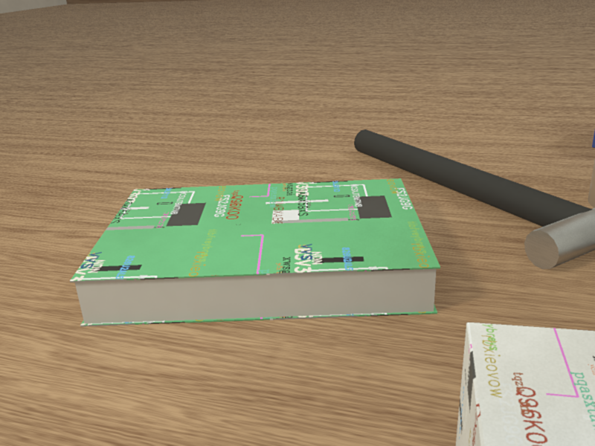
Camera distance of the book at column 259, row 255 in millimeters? 357
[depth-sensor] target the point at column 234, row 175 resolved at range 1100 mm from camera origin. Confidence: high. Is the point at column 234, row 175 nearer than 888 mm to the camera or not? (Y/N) N
